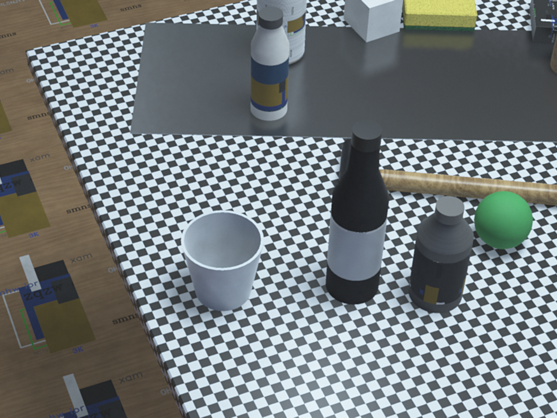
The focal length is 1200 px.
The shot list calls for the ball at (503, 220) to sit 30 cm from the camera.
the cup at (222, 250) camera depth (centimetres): 135
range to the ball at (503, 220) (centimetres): 135
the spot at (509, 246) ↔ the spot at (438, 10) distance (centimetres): 45
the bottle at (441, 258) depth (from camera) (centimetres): 127
